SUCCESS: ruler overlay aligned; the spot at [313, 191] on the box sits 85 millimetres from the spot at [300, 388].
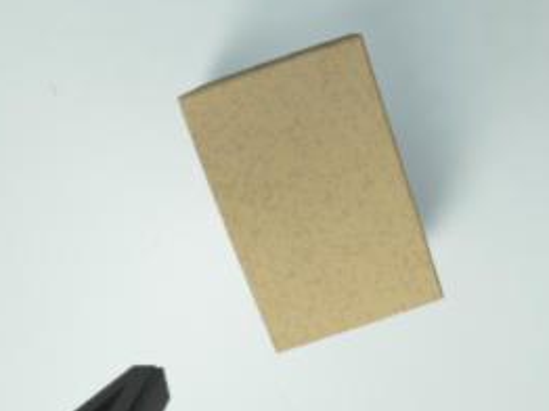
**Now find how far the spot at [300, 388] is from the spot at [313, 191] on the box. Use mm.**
85

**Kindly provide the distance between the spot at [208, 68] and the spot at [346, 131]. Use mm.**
57

